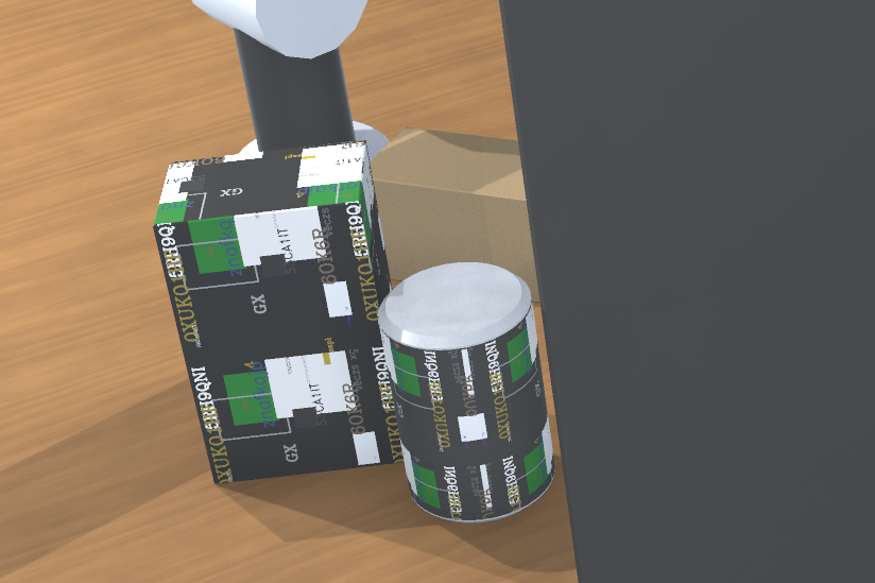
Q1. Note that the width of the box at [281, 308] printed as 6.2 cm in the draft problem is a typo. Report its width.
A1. 10.2 cm

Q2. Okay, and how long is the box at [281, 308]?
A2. 16.7 cm

